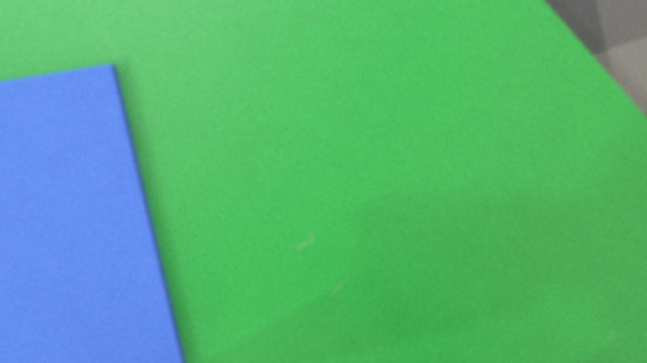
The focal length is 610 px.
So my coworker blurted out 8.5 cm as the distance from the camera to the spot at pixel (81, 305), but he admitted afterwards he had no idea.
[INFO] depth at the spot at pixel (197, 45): 10.6 cm
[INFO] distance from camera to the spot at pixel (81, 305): 11.5 cm
